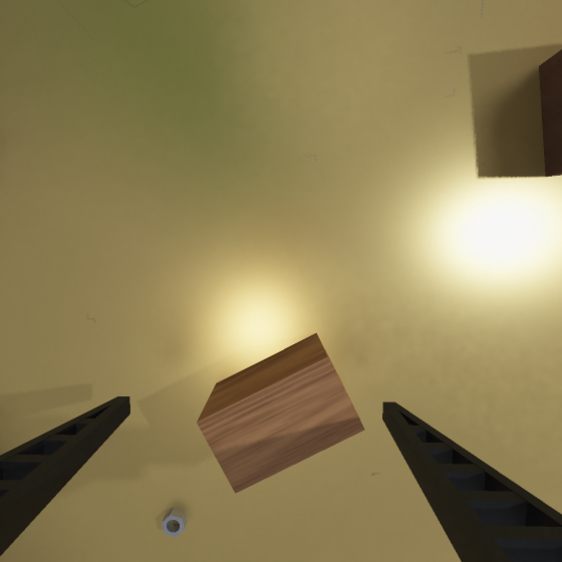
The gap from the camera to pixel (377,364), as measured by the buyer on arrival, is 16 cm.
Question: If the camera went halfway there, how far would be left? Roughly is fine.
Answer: 8 cm.

